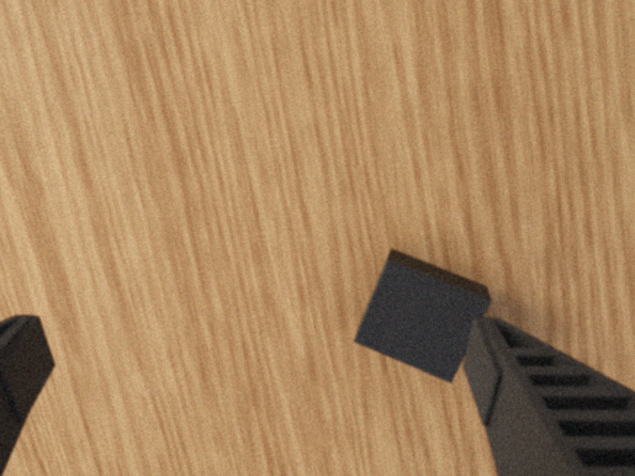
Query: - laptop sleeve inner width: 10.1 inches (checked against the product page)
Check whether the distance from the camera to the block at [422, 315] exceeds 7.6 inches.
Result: No.
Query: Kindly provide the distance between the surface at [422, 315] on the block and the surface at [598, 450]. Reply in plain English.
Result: Approximately 2.3 inches.
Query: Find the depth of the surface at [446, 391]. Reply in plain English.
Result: Approximately 5.7 inches.
